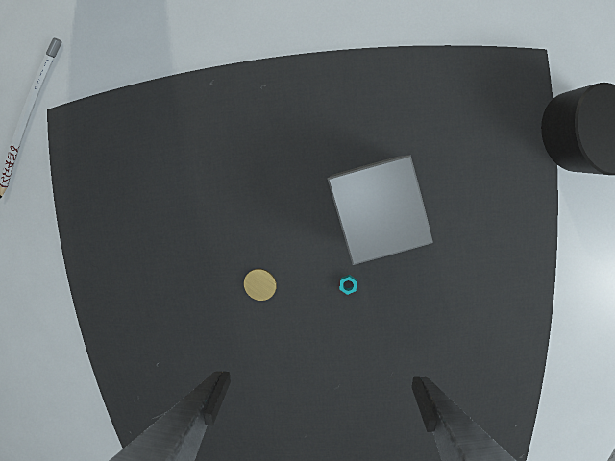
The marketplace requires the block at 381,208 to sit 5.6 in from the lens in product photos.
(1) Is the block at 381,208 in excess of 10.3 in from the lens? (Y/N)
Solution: N
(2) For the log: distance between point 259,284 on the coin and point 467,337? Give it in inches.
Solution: 5.3 in
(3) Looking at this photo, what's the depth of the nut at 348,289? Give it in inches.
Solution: 8.9 in
